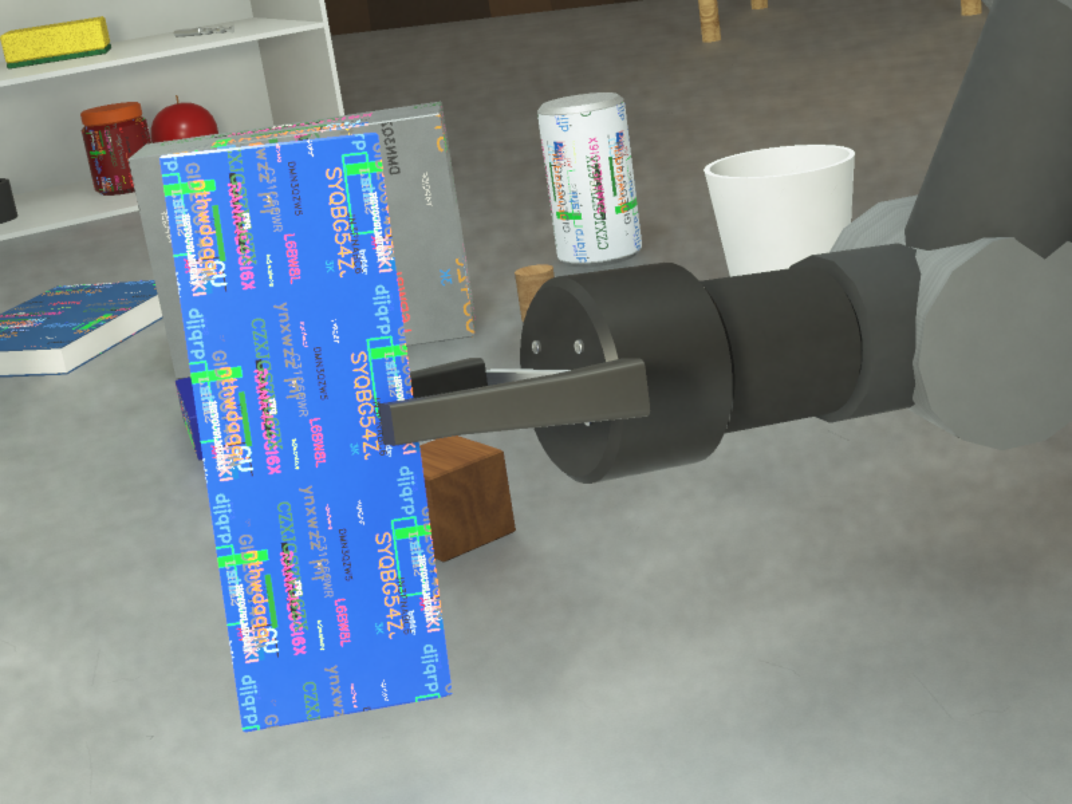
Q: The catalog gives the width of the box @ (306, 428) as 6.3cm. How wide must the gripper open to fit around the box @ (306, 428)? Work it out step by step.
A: Actual span ≈ 6.3 cm (given)
There's nothing to calculate: the width is 6.3 cm.
